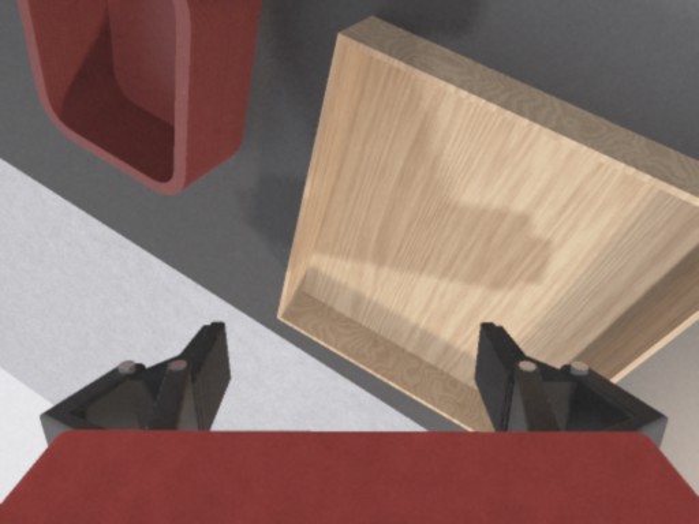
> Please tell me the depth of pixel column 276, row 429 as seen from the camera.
Roughly 2398 mm.
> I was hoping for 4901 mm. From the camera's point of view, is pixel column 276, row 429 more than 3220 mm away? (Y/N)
N.
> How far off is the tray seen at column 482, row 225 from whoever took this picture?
Roughly 233 mm.
